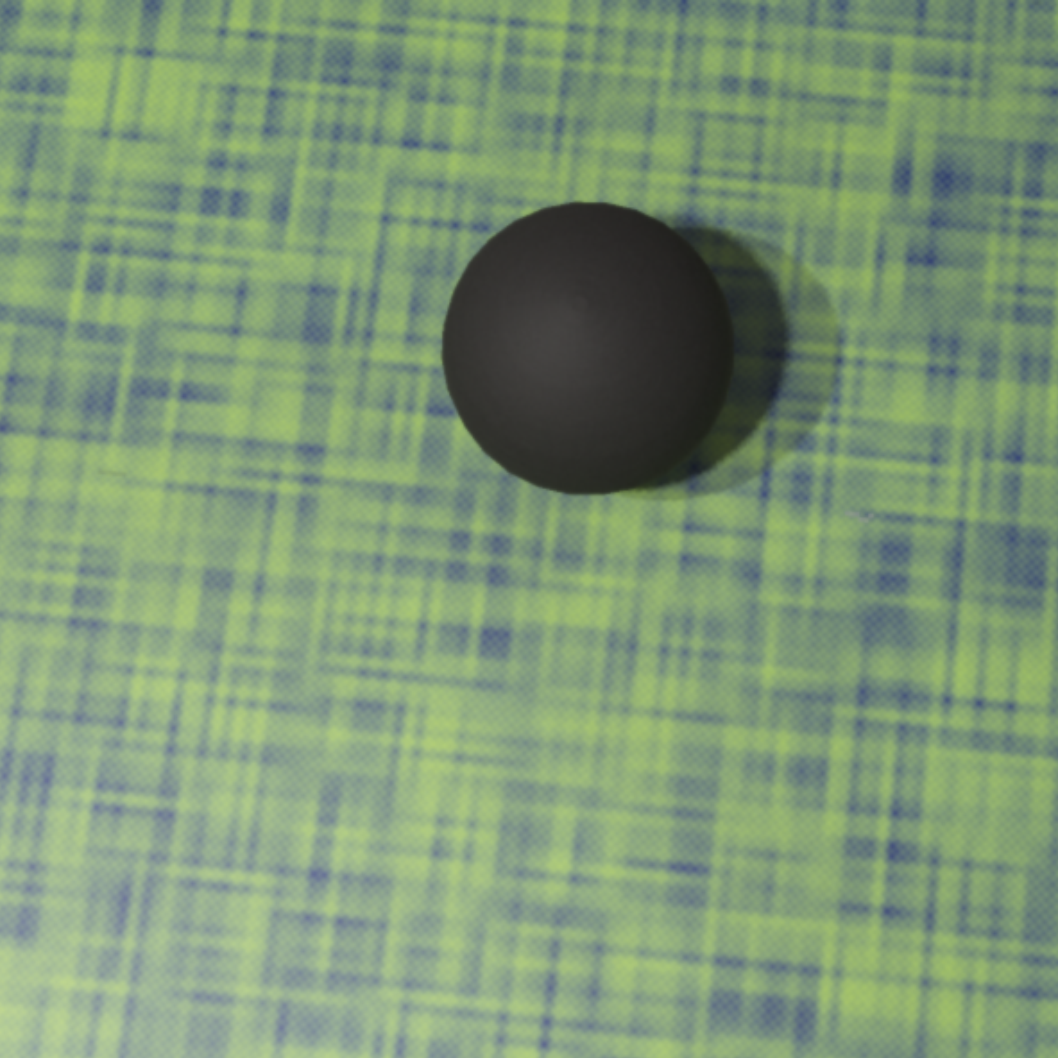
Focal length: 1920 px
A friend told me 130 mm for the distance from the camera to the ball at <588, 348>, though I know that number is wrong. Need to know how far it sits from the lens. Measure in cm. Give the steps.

Physical span ≈ 3.6 cm
Endpoints: (443, 349), (733, 349)
Span in the image = 733 − 443 = 290 px
Distance from the camera = focal length × physical span ÷ span in the image = 1920 × 3.6 ÷ 290 = 23.8 cm
